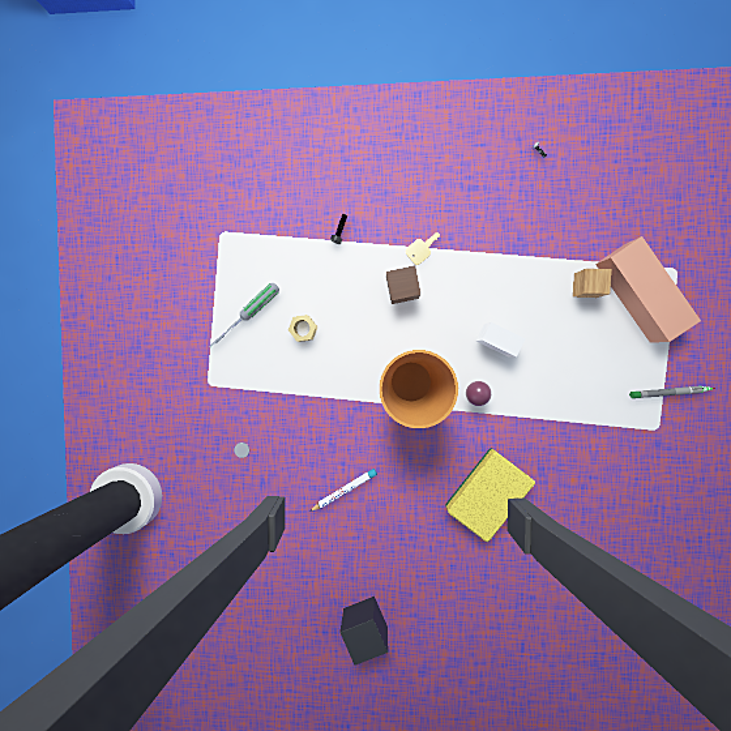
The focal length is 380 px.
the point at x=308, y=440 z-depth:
507 mm
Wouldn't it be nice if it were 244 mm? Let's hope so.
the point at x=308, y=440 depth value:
507 mm
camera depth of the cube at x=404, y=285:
459 mm
